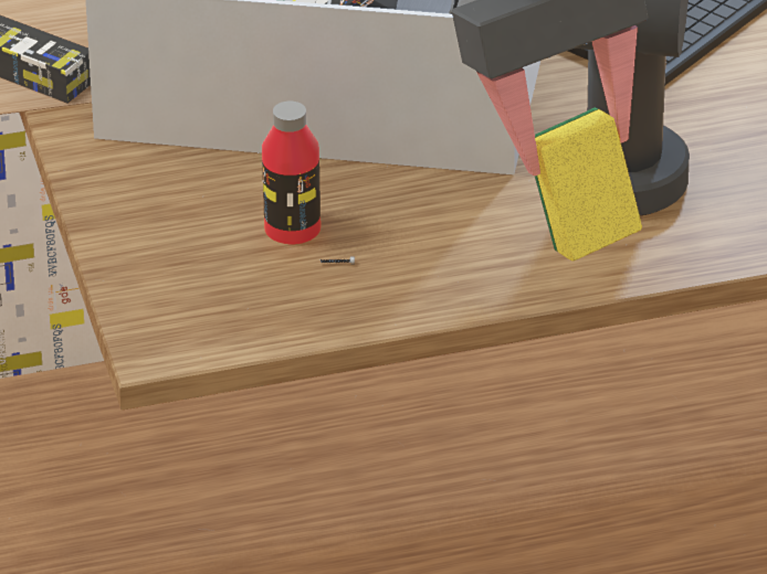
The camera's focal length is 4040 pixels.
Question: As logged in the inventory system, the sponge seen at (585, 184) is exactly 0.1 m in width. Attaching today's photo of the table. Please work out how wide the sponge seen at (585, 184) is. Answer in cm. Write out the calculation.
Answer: Actual size ≈ 10.0 cm (given)
No estimate is needed, so the answer is 10.0 cm.
